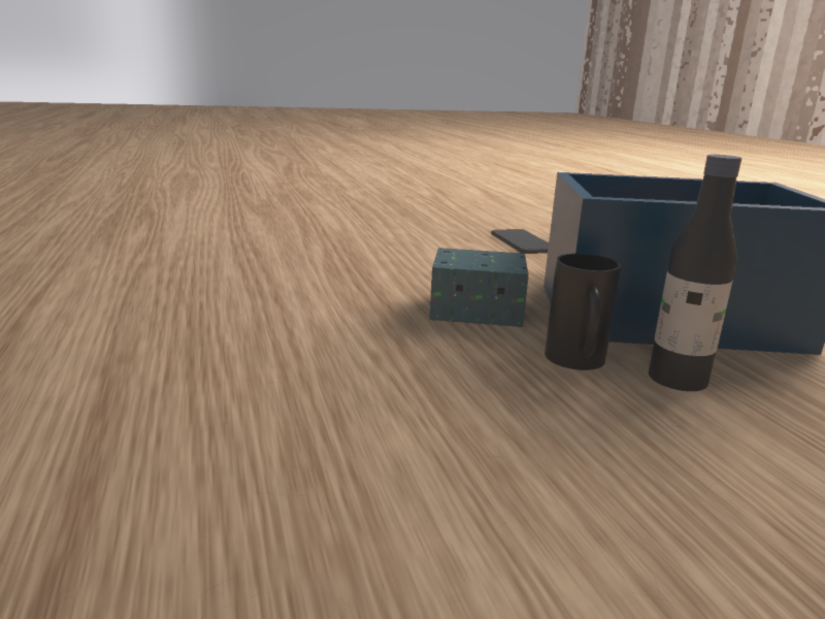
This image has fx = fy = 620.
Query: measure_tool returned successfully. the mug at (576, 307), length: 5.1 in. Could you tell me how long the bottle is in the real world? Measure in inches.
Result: 9.1 in
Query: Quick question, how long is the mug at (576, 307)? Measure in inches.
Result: 5.1 in
